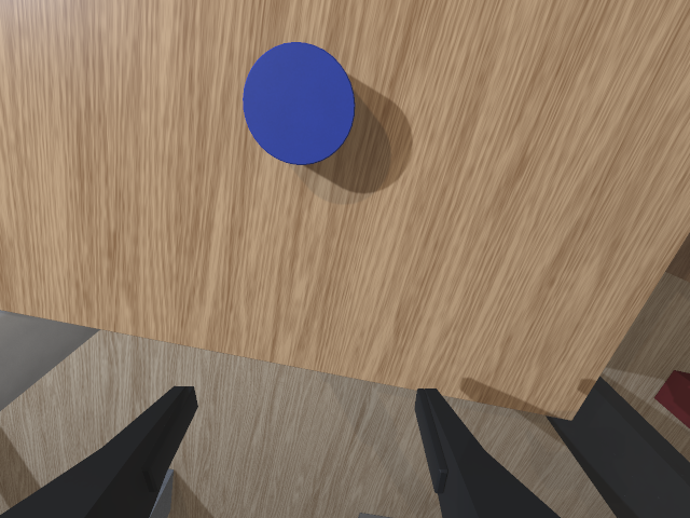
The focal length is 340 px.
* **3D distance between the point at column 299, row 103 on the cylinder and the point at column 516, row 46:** 11 cm
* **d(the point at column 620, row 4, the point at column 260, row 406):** 145 cm
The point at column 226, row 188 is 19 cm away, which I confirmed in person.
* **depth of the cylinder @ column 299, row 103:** 15 cm
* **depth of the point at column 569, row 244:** 20 cm
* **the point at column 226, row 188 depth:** 19 cm
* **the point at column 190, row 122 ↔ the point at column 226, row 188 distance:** 4 cm
